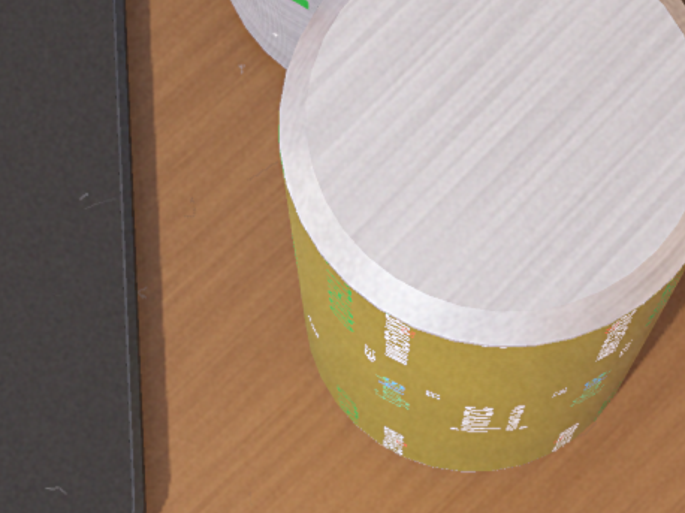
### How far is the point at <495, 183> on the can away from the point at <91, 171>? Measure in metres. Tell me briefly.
~0.14 m

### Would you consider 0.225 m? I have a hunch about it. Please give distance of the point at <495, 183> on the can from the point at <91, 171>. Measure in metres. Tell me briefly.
Around 0.14 m, point to point.

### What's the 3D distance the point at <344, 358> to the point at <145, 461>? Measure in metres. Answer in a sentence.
They're about 0.072 m apart.

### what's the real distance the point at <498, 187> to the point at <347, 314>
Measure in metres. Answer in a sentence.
It comes to 0.035 m.

